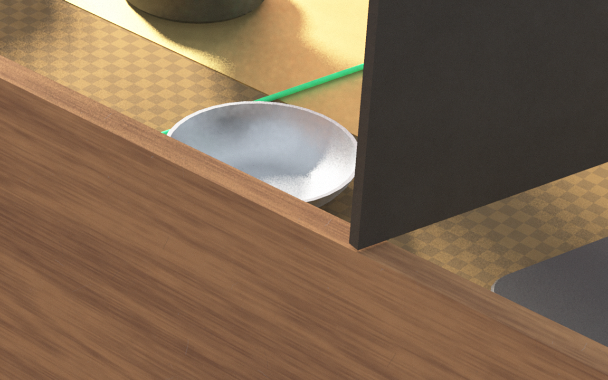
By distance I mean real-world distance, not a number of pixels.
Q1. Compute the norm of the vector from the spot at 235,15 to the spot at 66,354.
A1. 41 centimeters

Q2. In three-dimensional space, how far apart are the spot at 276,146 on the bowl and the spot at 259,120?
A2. 2.2 centimeters

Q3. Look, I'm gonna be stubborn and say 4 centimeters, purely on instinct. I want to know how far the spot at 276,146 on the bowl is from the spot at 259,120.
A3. 2.2 centimeters

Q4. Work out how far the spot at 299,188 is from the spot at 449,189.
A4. 30.9 centimeters

